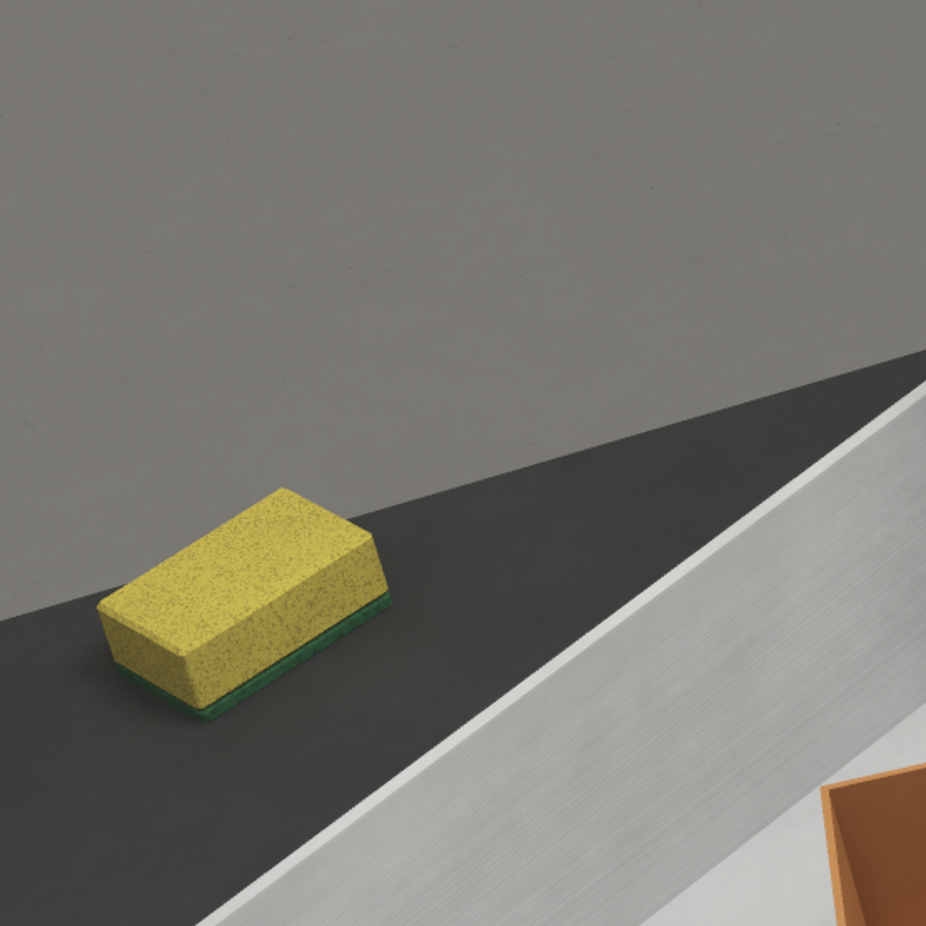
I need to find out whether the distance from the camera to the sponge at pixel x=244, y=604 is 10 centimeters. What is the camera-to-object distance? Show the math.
Real span ~ 10.9 cm
Edges: (126, 679), (363, 531)
Span in pixels = sqrt((363 - 126)**2 + (679 - 531)**2) = 279 px
Focal length ~ 7050 px
Distance from the camera = focal length * real span / span in pixels = 7050 * 10.9 / 279 = 275.4 cm
